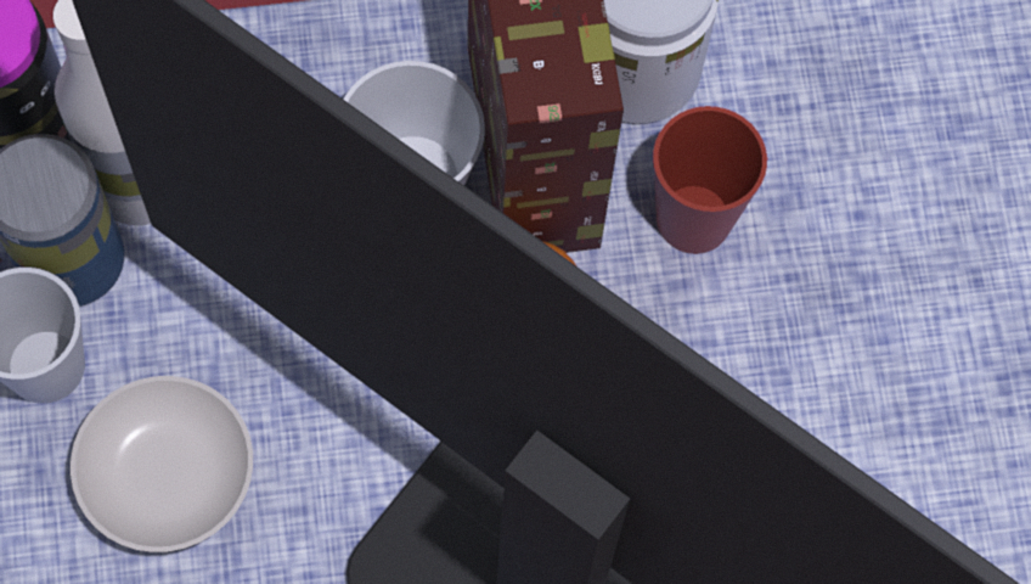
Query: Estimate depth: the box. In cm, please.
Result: 119.8cm or so.
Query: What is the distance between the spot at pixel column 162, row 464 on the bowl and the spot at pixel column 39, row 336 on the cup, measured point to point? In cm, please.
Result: About 11.2cm.
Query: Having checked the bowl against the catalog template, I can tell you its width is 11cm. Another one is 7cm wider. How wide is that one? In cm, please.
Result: It works out to 18cm.
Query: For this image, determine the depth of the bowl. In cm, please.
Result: 138.5cm.
